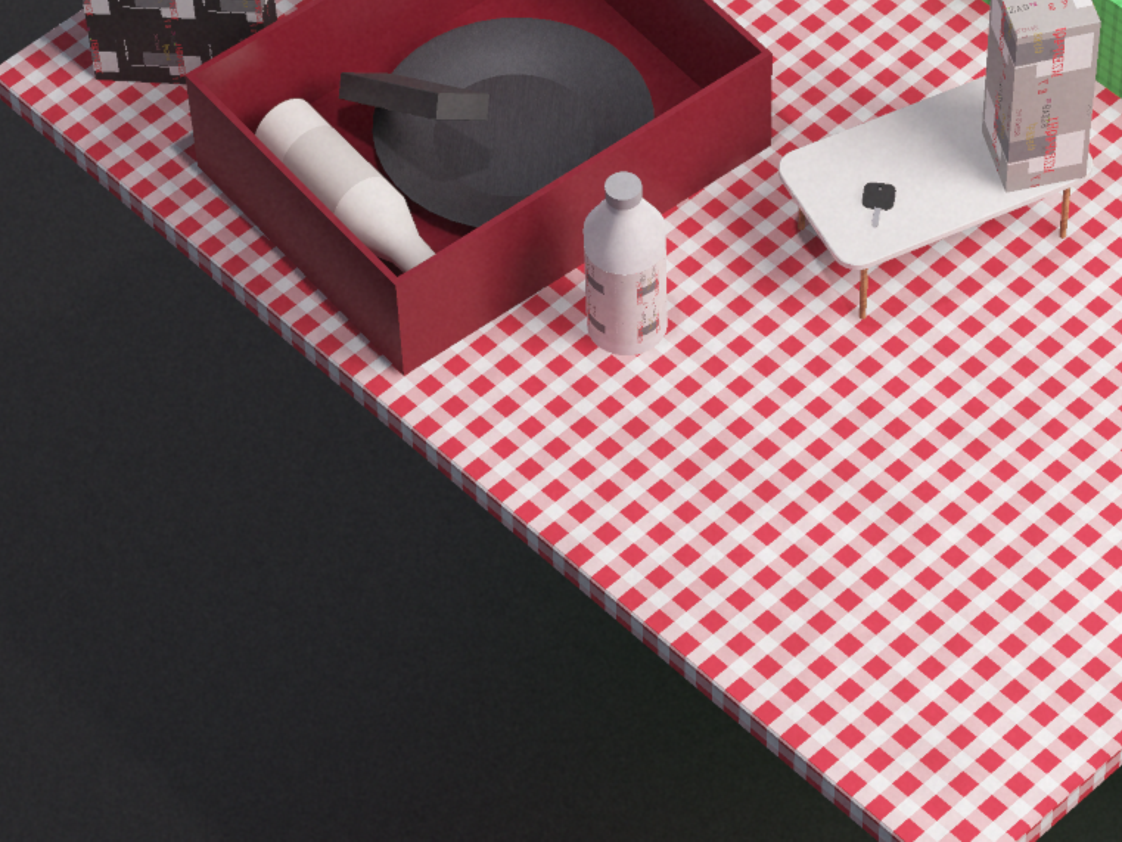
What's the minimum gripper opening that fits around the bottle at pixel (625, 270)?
0.07 m

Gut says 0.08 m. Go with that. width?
0.07 m

